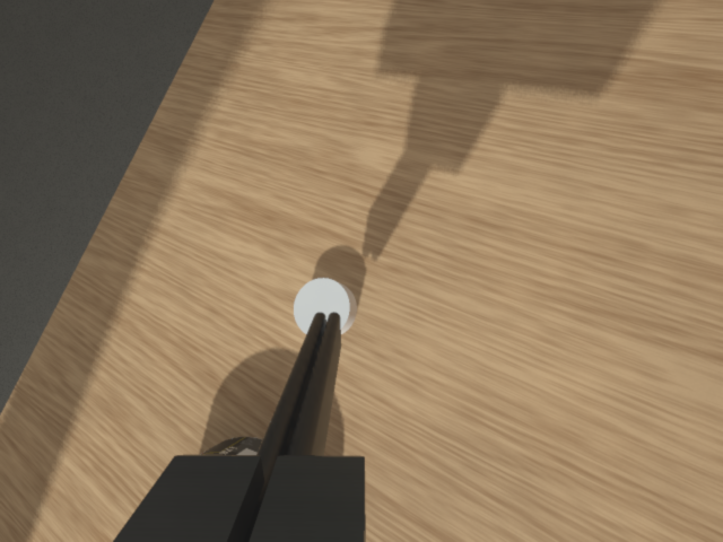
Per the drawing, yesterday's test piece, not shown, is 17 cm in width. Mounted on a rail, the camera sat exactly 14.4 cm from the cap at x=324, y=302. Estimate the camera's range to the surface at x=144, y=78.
approx. 158.9 cm
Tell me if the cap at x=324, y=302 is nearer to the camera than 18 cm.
yes
